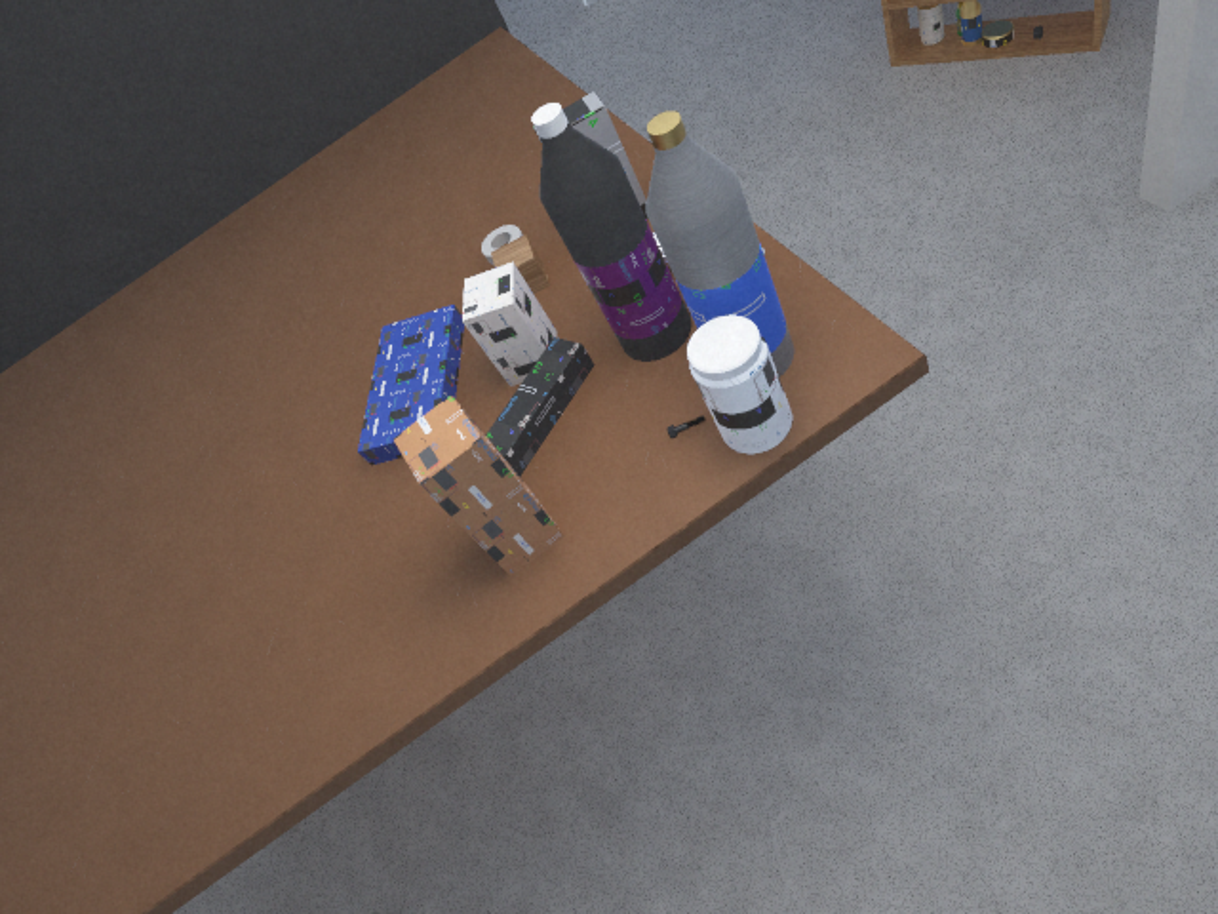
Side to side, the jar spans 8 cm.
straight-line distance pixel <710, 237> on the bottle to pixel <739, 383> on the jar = 15 cm.
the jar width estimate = 8 cm.
